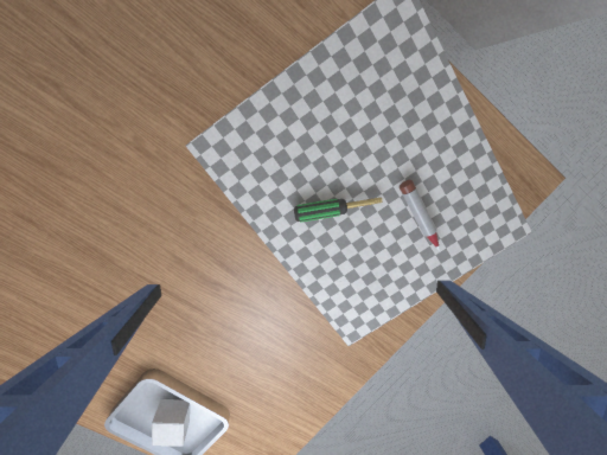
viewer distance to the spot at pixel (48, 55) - 13.9 in
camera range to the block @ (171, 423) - 18.3 in
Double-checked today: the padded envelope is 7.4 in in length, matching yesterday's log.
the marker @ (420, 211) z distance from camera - 16.5 in
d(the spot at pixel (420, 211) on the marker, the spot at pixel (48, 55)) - 17.1 in
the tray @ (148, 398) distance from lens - 19.6 in
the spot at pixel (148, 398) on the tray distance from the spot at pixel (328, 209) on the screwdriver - 14.9 in
